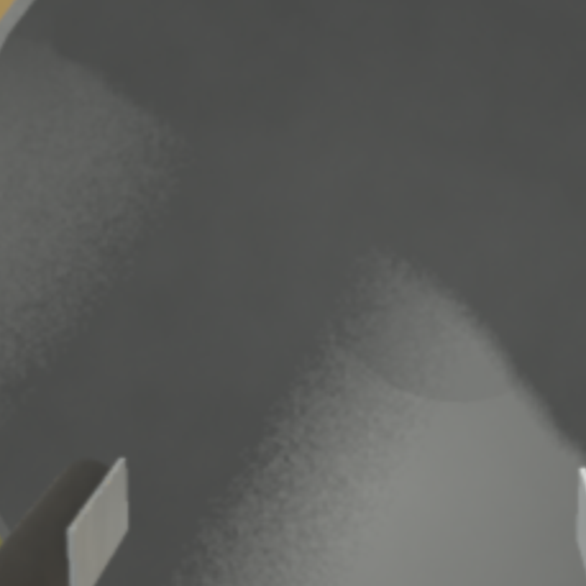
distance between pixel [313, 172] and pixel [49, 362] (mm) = 74
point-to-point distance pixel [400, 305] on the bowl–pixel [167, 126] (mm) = 70
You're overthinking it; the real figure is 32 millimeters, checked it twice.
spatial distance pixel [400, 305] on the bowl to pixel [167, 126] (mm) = 32
